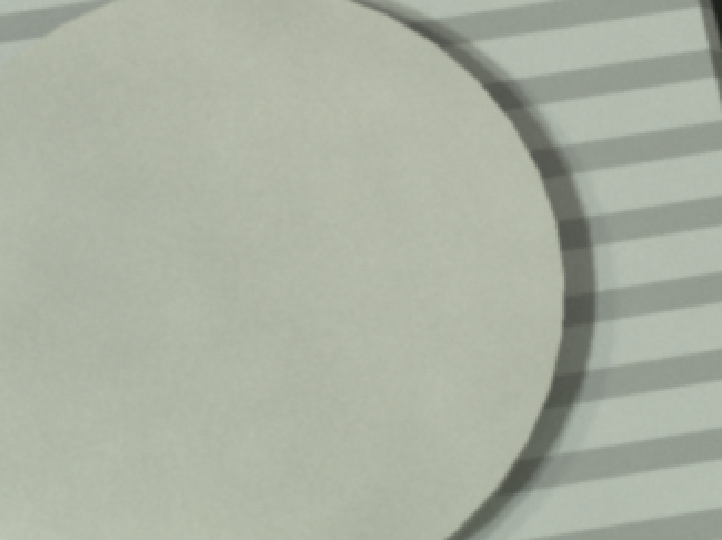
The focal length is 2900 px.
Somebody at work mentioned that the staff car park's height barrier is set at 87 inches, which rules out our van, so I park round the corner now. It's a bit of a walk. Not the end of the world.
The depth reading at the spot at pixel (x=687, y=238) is 14.9 inches.
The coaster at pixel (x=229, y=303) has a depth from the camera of 14.6 inches.
